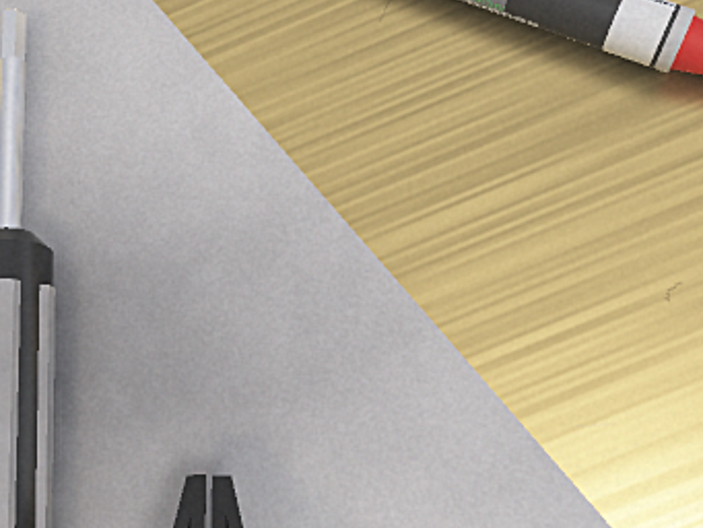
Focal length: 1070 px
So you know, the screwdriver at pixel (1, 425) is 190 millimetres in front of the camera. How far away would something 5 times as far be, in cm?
95 centimeters
